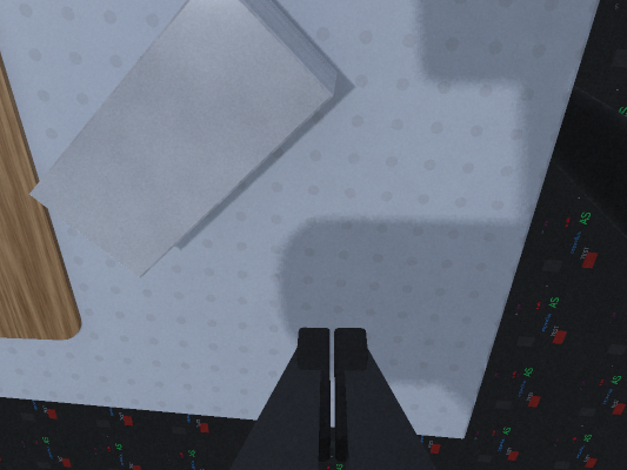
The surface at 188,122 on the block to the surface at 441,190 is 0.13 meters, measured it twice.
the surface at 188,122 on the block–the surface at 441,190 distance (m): 0.13
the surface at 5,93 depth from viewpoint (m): 0.24
